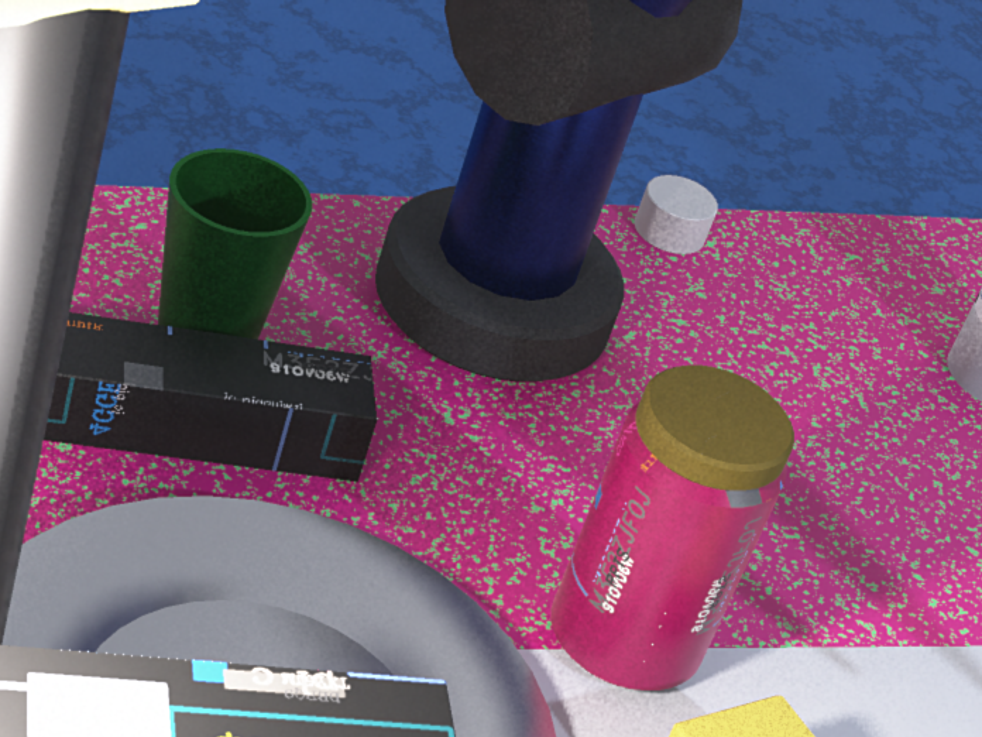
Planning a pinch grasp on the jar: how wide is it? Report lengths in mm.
72mm
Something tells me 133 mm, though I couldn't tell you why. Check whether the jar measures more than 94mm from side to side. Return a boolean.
False
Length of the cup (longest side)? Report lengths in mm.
88mm
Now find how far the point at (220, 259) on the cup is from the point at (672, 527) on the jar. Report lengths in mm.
258mm
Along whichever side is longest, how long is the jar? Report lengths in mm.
149mm
